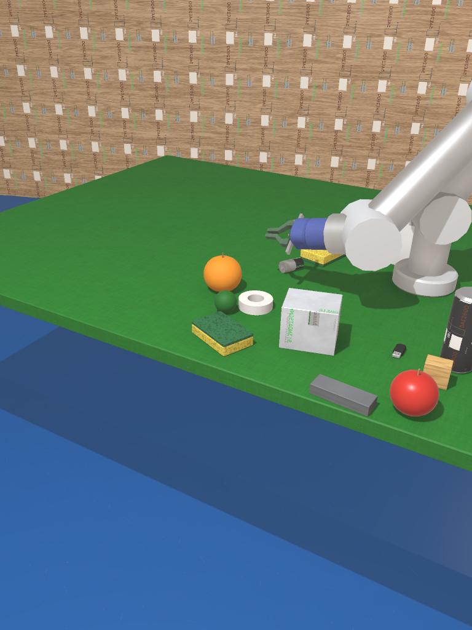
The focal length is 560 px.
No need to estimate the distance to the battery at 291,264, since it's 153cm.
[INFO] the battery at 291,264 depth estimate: 153cm
